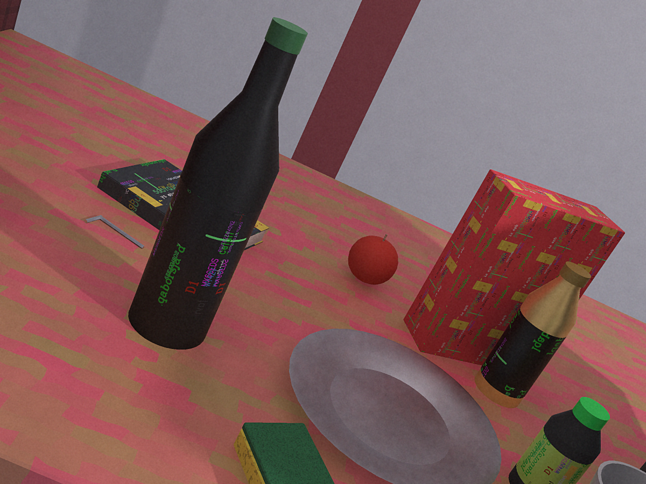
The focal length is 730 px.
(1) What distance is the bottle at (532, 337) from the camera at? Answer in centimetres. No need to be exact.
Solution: 79
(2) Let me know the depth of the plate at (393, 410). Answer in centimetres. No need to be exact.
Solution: 72
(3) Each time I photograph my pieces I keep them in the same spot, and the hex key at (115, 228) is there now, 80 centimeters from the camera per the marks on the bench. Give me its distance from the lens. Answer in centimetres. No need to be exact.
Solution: 80
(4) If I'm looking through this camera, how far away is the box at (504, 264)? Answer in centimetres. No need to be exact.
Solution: 82
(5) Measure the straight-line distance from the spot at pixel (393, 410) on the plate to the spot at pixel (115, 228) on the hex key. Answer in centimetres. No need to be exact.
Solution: 35
